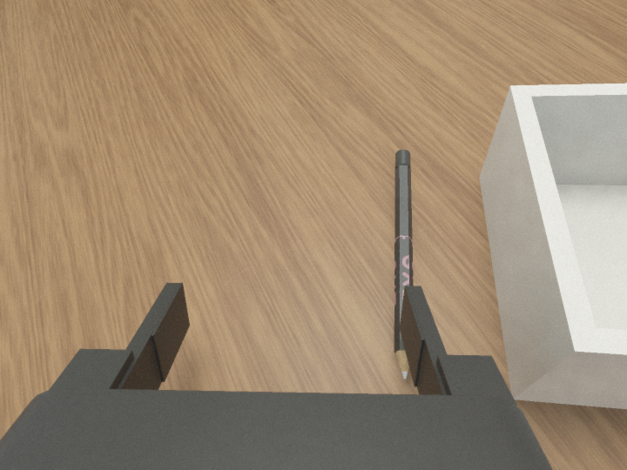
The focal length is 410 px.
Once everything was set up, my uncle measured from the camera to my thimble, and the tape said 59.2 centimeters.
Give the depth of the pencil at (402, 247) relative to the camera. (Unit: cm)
roughly 19.2 centimeters

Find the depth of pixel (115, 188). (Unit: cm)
roughly 24.5 centimeters

